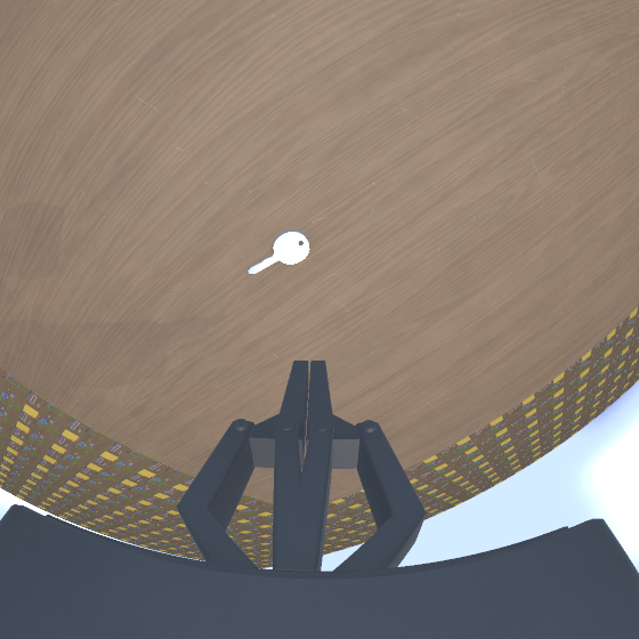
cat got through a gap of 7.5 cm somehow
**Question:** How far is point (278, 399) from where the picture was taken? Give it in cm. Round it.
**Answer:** 33

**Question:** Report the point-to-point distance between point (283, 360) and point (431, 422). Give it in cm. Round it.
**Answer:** 25

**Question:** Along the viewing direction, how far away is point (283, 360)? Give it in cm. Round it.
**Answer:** 30

